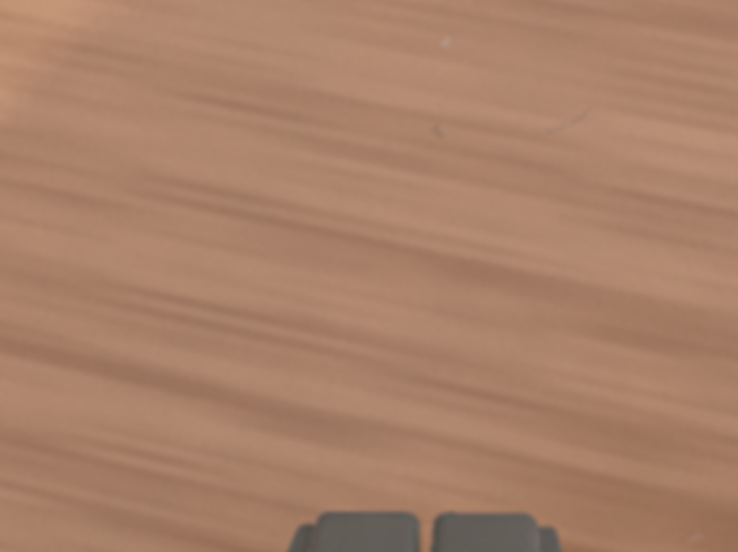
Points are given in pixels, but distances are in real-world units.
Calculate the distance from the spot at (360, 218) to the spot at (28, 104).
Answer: Approx. 4.1cm.
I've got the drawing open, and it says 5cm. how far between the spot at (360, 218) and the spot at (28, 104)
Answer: 5cm.
